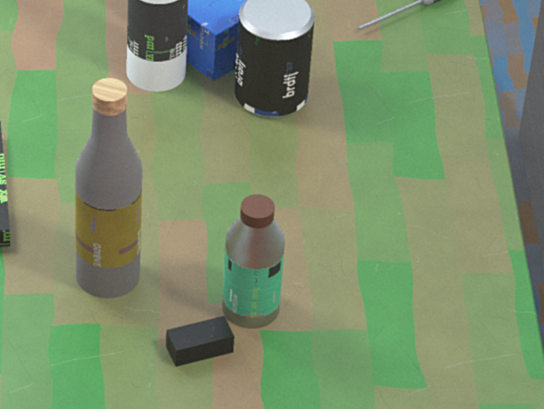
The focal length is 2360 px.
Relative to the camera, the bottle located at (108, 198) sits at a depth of 2.08 metres.
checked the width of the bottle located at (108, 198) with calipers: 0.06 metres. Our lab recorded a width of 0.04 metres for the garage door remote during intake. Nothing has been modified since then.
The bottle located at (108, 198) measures 0.06 metres across.
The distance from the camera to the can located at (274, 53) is 2.33 metres.
